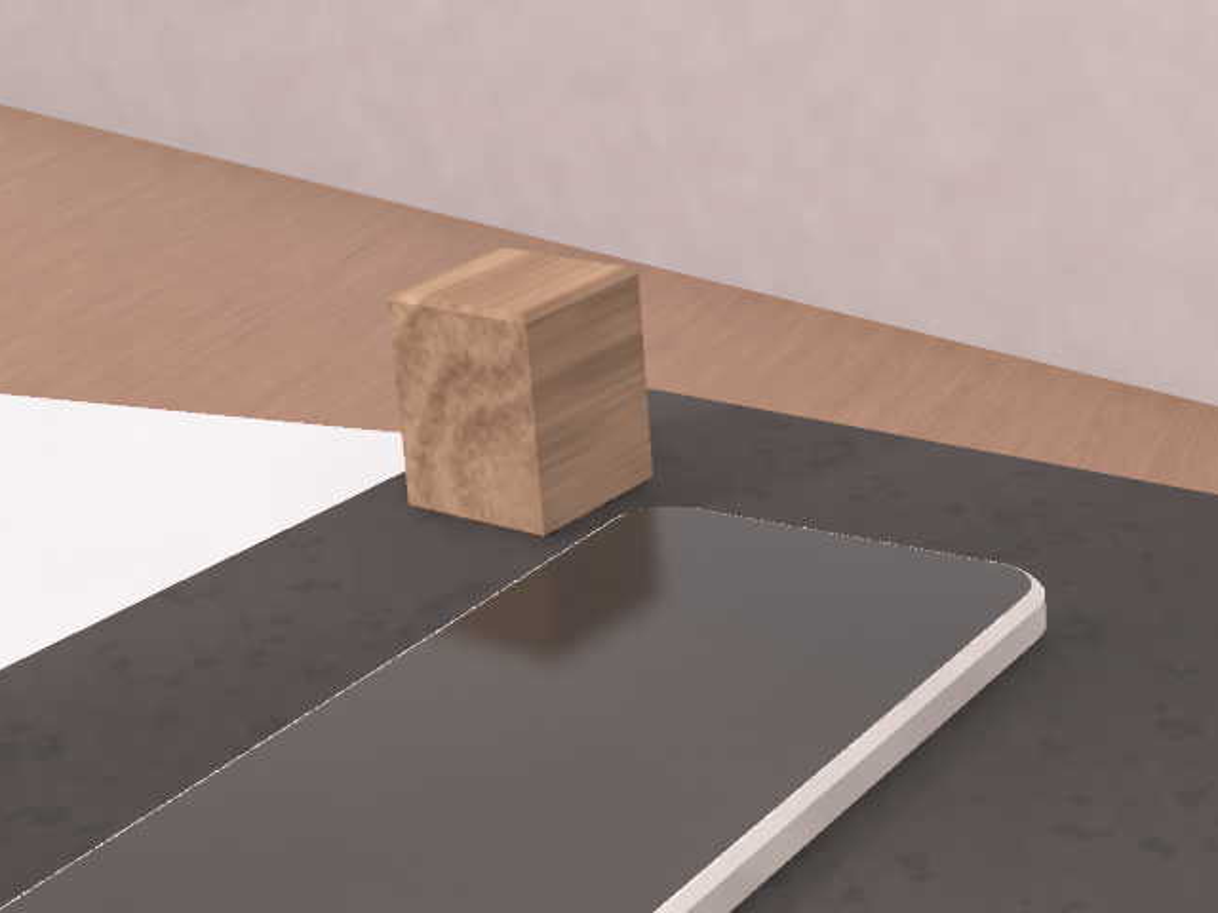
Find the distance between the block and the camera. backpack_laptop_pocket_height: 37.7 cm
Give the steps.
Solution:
Physical span ≈ 4.2 cm
Edge pixels: (399, 401), (645, 384)
Span in pixels = √((645 - 399)² + (401 - 384)²) = 247 px
Focal length ≈ 2750 px
Depth = focal length · physical span / span in pixels = 2750 · 4.2 / 247 = 46.8 cm
